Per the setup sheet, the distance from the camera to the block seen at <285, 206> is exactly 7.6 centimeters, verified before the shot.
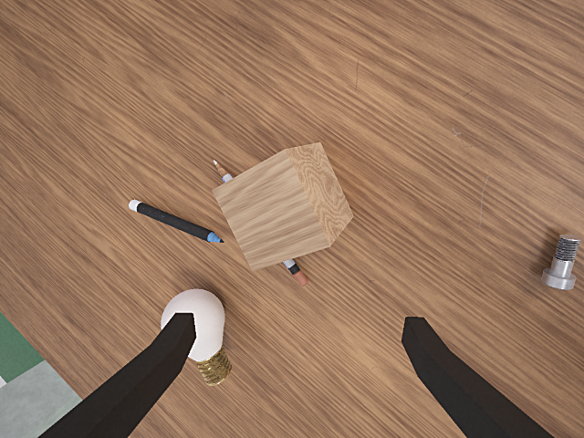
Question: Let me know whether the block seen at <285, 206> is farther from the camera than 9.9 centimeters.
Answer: No.

